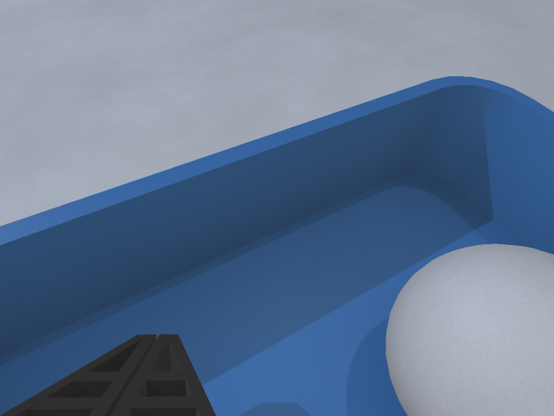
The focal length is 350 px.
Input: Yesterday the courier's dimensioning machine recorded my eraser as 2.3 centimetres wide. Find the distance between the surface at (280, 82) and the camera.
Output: 19.6 centimetres
